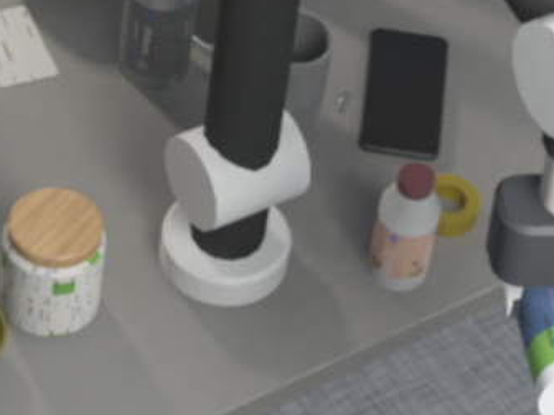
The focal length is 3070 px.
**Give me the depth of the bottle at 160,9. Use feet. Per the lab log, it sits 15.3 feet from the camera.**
15.3 feet.

